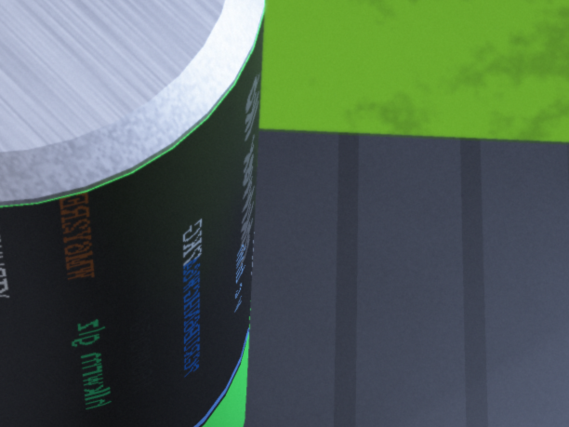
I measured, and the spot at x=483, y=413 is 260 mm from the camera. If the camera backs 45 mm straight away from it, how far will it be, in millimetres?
305 mm
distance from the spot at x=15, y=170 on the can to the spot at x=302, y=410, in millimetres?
97 mm
